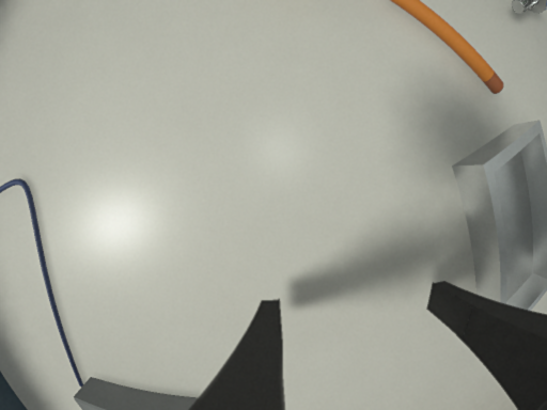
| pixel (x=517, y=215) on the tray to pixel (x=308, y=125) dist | 138 millimetres |
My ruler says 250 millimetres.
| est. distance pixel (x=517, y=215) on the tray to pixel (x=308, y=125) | 250 millimetres |
